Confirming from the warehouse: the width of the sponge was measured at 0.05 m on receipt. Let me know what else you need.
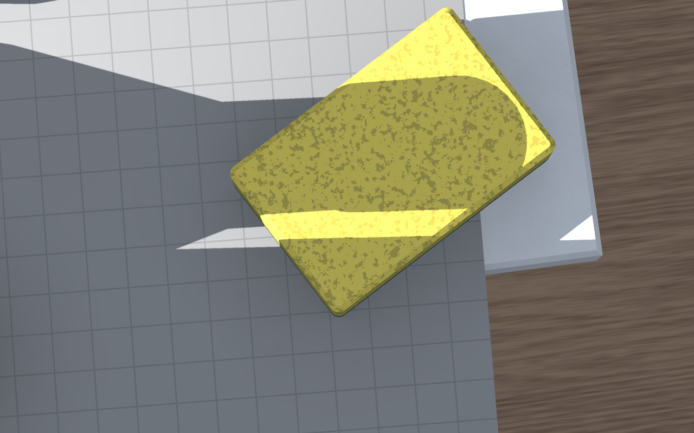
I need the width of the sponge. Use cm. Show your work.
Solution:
Real size = 5.0 cm (given)
No estimate is needed, so the answer is 5.0 cm.
